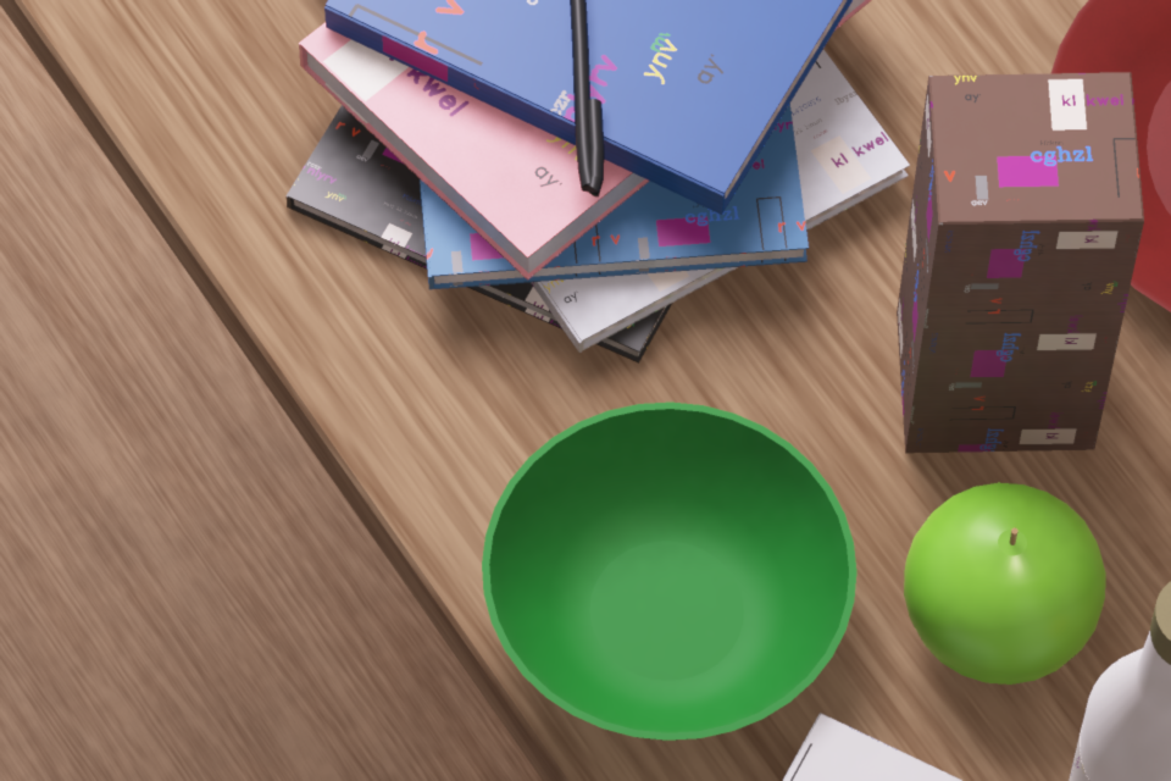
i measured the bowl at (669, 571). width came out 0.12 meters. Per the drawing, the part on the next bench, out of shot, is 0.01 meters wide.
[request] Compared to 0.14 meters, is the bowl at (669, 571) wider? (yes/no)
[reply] no
